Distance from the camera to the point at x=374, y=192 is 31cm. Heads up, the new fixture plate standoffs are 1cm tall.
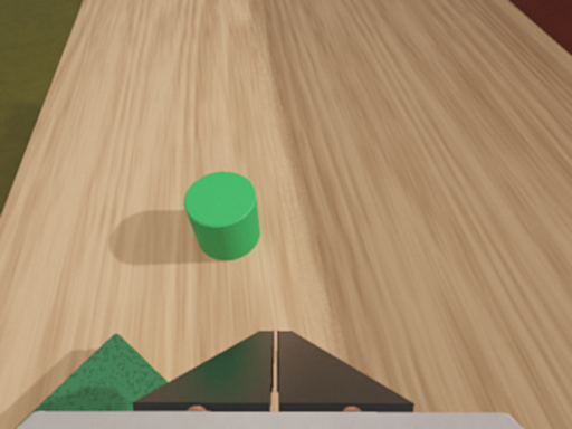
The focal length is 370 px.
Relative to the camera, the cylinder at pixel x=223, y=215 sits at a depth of 24cm.
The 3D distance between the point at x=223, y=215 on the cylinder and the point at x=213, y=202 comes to 1.3cm.
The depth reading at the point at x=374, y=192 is 31cm.
